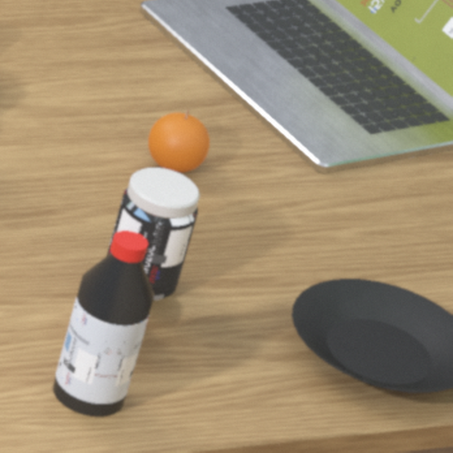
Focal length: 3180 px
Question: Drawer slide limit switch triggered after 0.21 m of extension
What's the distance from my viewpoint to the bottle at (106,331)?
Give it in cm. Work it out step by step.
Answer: Actual size ≈ 6.5 cm
Edges: (72, 313), (143, 332)
Size in the image = √((143 − 72)² + (332 − 313)²) = 73 px
Depth = focal length × actual size ÷ size in the image = 3180 × 6.5 ÷ 73 = 283.2 cm
